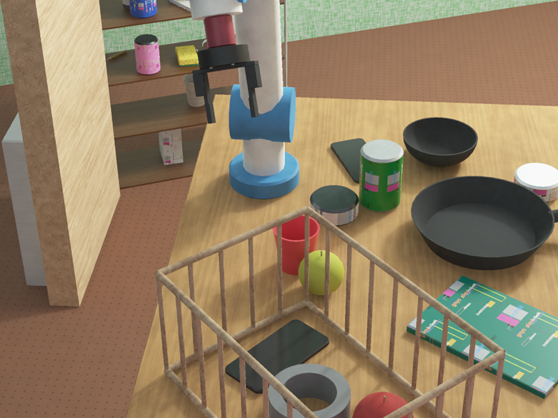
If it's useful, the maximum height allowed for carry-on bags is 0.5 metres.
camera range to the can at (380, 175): 1.92 metres
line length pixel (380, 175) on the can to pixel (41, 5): 1.17 metres
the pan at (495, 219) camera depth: 1.94 metres
